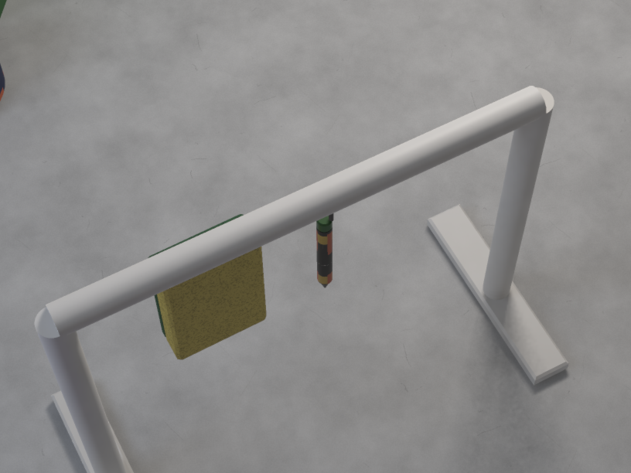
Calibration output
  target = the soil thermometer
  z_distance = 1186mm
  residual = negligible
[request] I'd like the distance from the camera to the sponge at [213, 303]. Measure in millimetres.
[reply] 870mm.
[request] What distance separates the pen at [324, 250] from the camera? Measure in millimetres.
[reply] 886mm.
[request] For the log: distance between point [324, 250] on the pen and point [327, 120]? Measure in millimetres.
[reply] 313mm.
